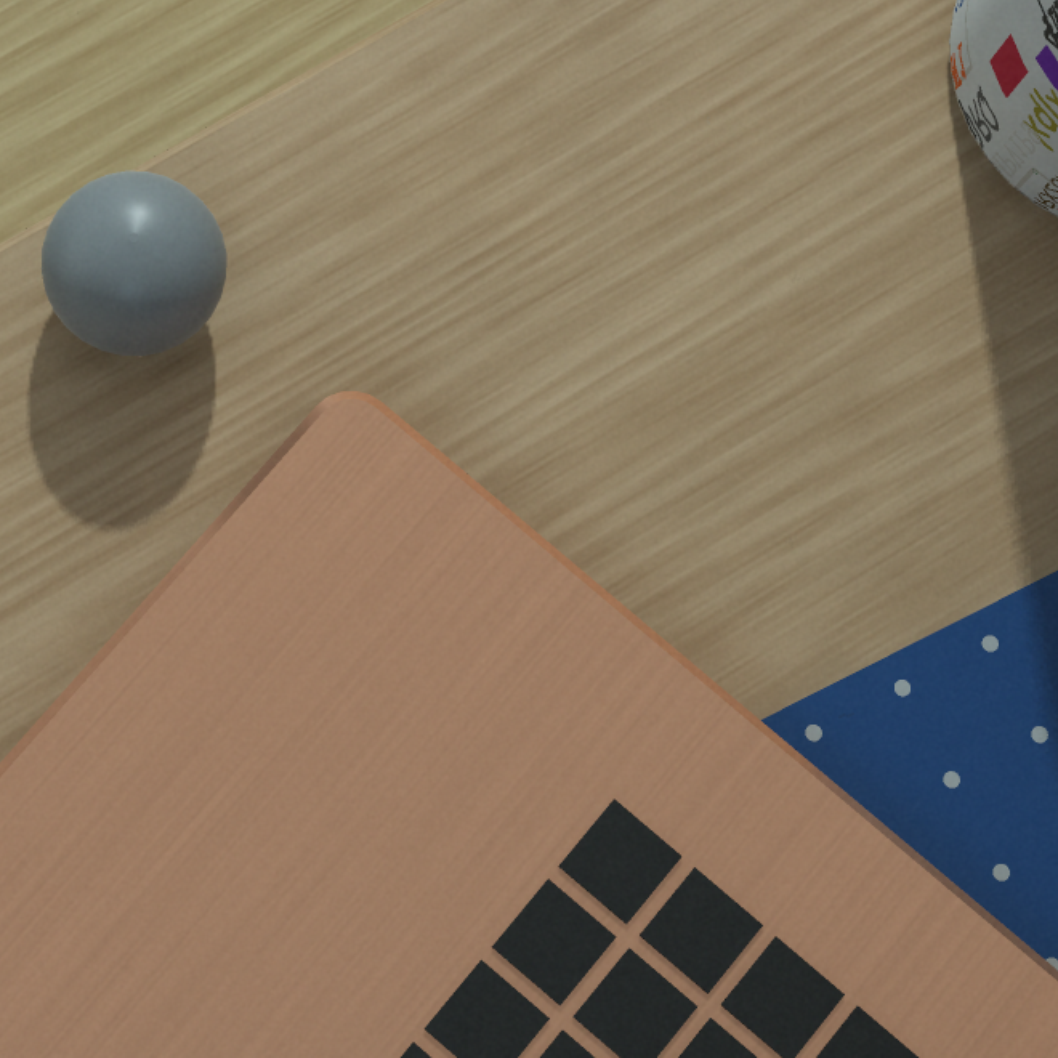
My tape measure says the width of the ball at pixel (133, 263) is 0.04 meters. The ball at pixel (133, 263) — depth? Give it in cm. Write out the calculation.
Actual size = 4.0 cm, as given
Edges: (42, 263), (225, 263)
Apparent size = 225 − 42 = 183 px
Focal length ≈ 3100 px
Distance = focal length × actual size ÷ apparent size = 3100 × 4.0 ÷ 183 = 67.8 cm
